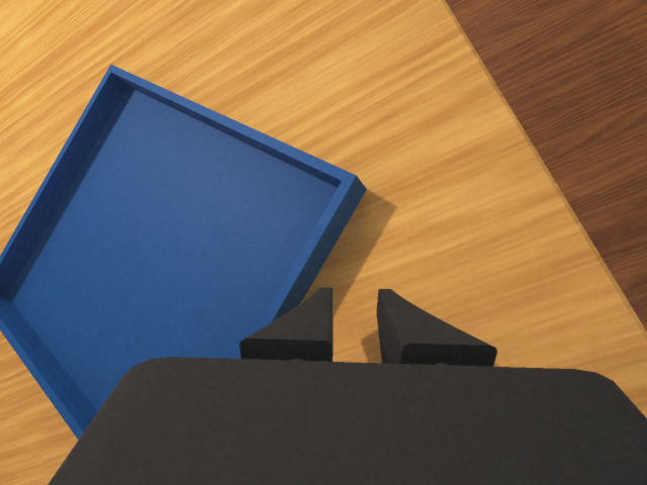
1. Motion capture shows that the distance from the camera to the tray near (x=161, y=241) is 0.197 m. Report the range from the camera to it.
0.197 m.
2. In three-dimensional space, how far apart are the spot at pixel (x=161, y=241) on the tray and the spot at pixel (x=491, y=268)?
Approx. 0.163 m.
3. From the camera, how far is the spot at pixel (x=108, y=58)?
Approx. 0.259 m.
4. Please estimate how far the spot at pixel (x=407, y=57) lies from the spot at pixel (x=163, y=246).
Approx. 0.156 m.
